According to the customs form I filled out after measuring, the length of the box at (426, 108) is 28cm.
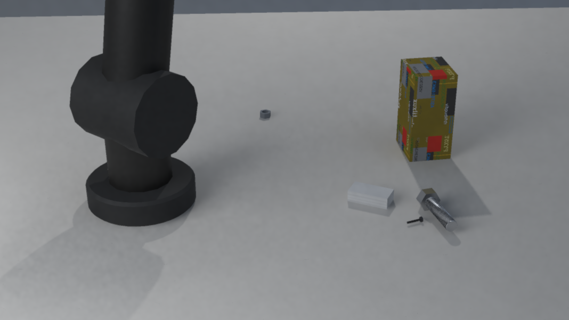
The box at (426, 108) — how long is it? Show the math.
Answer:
Physical span ≈ 28.0 cm (as stated)
There's nothing to calculate: the length is 28.0 cm.
